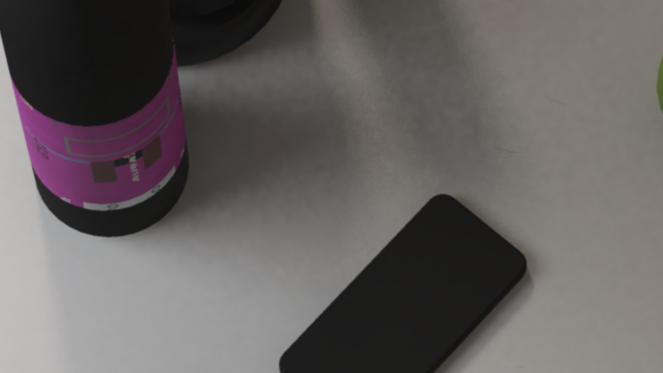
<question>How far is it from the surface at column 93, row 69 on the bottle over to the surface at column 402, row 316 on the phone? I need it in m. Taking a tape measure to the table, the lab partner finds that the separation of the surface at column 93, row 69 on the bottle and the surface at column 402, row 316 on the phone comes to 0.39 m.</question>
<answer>0.39</answer>
